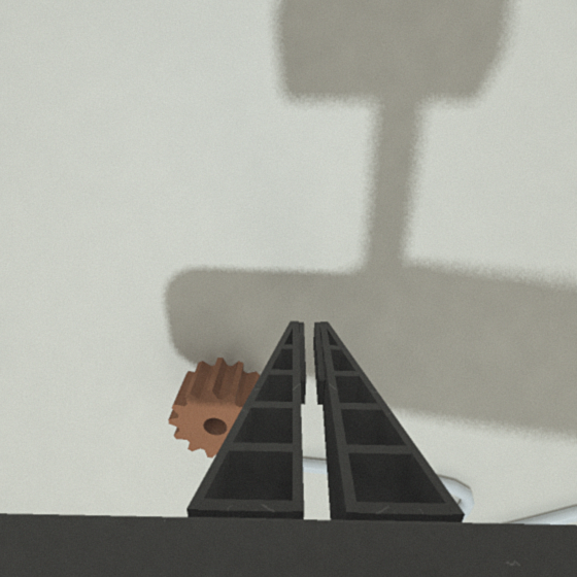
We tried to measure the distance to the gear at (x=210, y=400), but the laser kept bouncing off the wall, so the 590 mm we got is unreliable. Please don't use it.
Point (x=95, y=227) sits 154 mm from the camera.
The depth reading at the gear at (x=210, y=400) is 164 mm.
